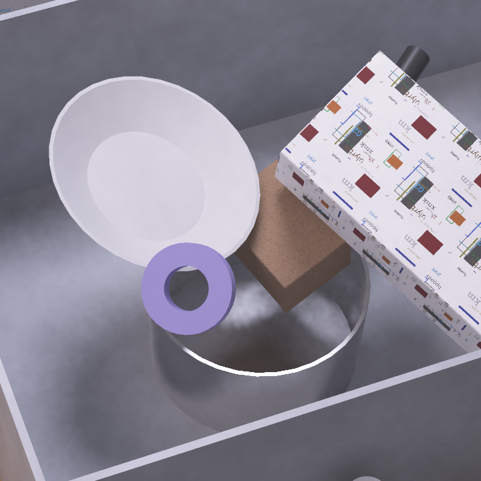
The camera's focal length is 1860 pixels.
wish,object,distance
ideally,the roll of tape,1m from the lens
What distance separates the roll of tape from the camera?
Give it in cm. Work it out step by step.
True size ≈ 6.7 cm
Endpoints: (141, 288), (235, 288)
Size in the image = 235 - 141 = 94 px
Distance from the camera = focal length × true size / size in the image = 1860 × 6.7 / 94 = 132.6 cm
